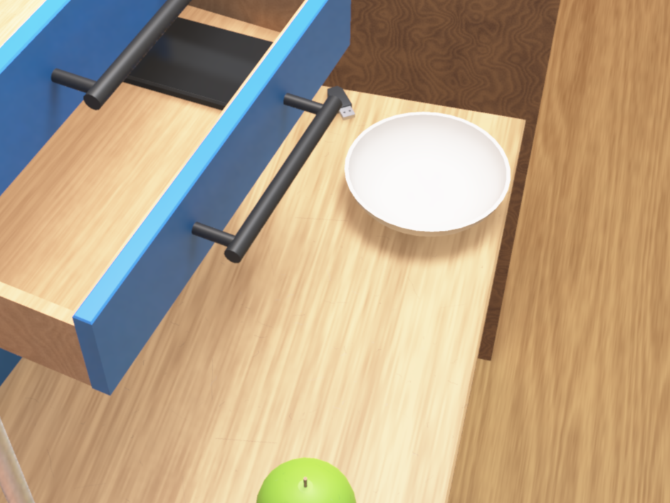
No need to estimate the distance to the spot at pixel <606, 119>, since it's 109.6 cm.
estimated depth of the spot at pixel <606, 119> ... 109.6 cm
